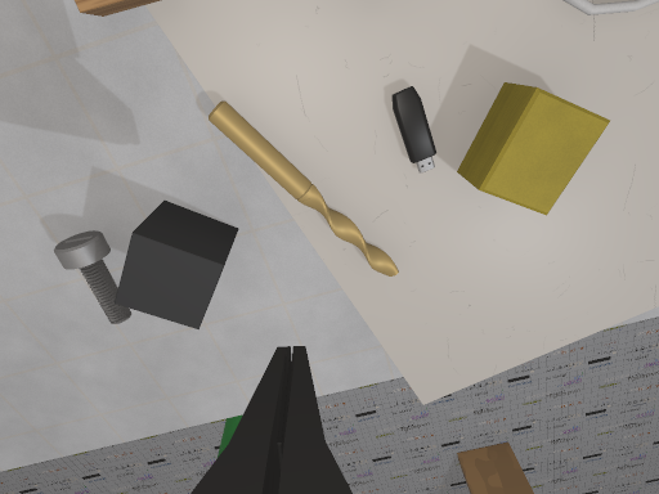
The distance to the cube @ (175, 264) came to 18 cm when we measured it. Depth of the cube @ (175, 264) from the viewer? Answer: 18 cm
